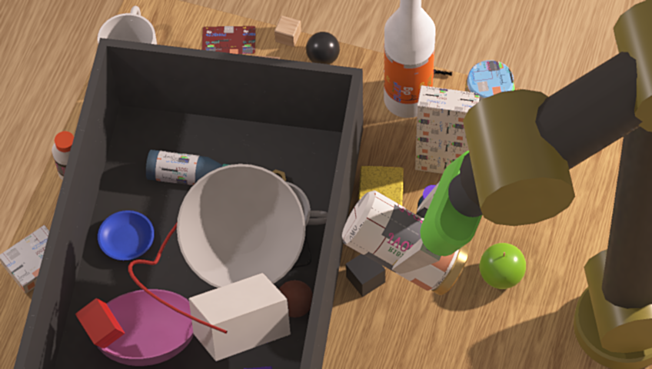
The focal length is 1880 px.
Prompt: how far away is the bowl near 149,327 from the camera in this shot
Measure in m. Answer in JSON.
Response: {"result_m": 2.77}

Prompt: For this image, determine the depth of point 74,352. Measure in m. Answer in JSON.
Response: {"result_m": 2.75}

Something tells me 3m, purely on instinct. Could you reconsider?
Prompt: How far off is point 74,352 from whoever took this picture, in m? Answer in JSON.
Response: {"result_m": 2.75}

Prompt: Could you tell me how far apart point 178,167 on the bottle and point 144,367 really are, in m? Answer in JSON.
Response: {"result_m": 0.32}

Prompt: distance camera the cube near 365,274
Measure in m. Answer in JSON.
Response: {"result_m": 2.76}

